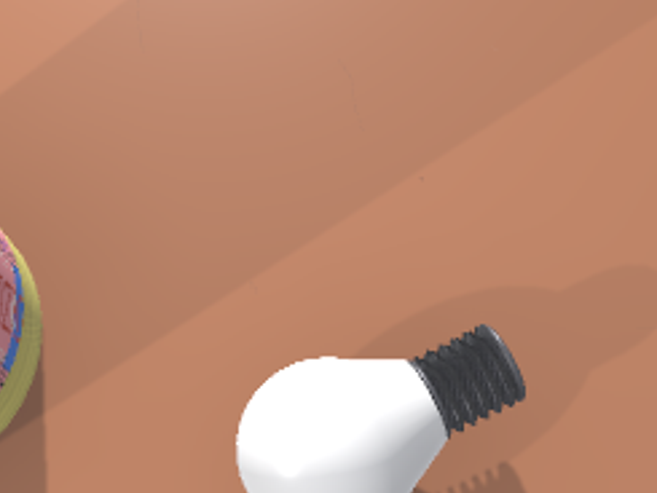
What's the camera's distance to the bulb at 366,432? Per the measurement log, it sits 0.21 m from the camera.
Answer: 0.21 m
